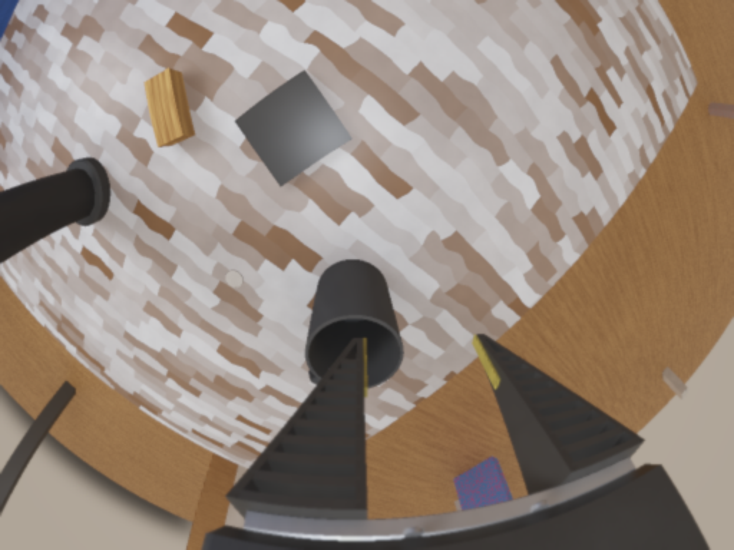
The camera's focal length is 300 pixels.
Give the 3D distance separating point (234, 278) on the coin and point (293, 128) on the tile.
approx. 0.181 m
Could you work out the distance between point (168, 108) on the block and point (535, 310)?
approx. 1.512 m
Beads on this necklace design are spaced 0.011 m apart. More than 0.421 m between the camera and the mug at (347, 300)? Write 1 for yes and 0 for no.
0
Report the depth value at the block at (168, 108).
approx. 0.218 m
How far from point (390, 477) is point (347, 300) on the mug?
approx. 2.2 m
